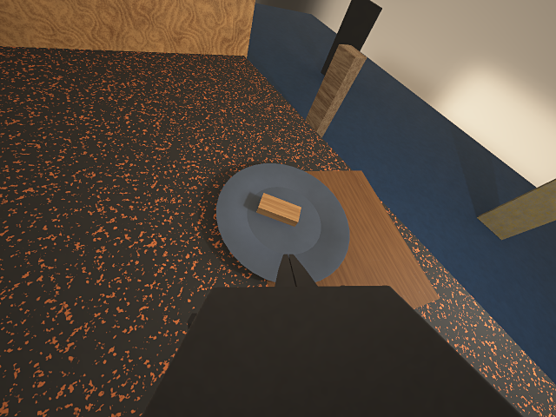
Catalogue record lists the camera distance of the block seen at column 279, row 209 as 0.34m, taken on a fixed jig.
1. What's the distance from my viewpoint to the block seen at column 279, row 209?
Using the given value, 0.34m.
